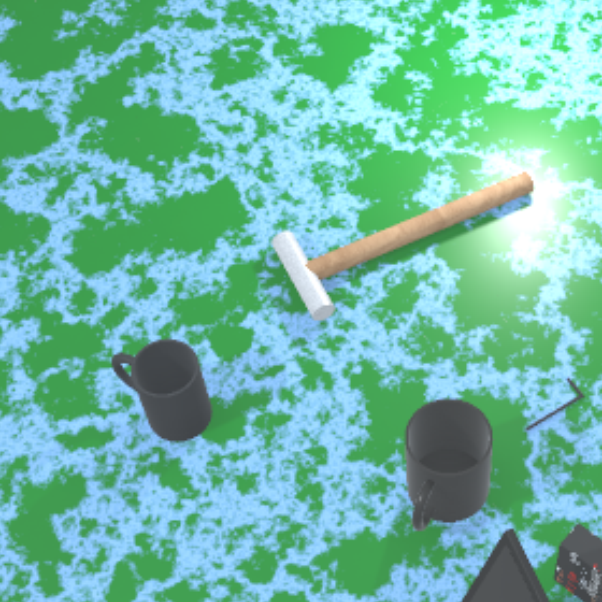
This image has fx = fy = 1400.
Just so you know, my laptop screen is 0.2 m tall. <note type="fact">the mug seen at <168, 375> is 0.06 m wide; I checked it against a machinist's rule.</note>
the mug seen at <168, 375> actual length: 0.1 m
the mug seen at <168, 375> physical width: 0.06 m
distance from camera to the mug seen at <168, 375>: 1.39 m
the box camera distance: 1.23 m
